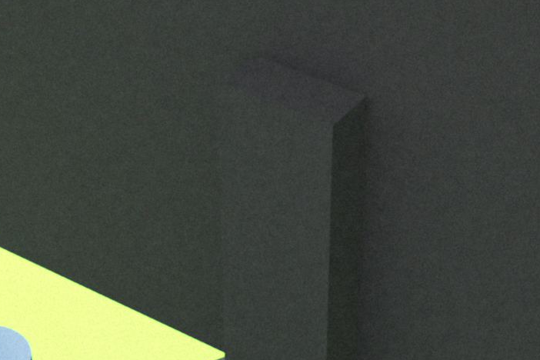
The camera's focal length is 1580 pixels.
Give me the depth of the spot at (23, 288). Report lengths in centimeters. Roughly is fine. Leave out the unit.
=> 97
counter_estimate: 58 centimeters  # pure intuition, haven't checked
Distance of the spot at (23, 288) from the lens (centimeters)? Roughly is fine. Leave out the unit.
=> 97
